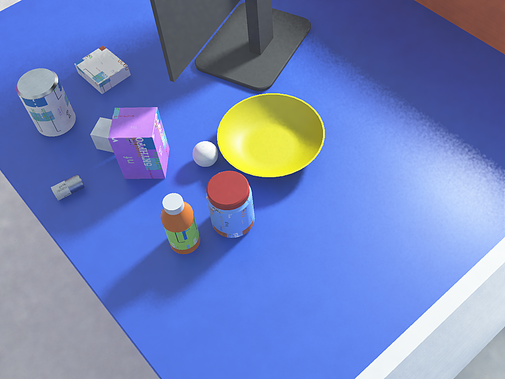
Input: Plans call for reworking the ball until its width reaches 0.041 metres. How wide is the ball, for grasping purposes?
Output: My estimate is 0.043 metres.
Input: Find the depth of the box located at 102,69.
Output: Around 1.173 metres.
